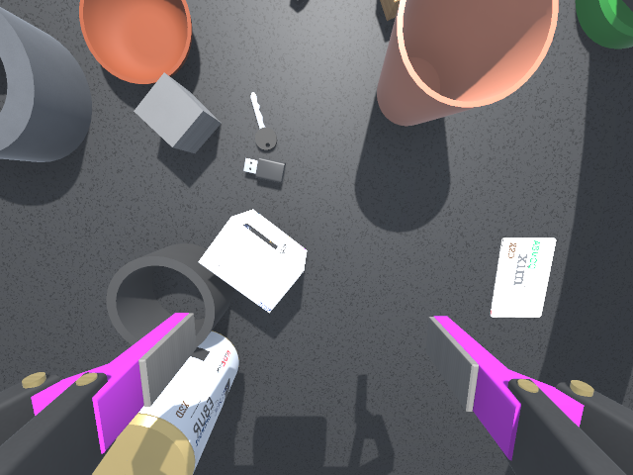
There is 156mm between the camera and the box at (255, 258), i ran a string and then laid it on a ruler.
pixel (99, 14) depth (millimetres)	169
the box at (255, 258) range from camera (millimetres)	156
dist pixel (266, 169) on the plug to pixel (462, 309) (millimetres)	204
